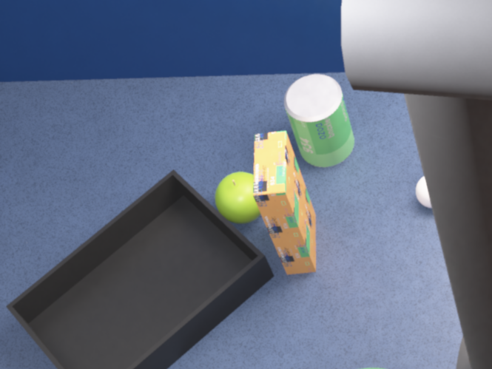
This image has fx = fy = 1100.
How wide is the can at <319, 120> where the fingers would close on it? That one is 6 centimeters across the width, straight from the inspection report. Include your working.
Real size ≈ 6.0 cm (from the question)
So the width is 6.0 cm.
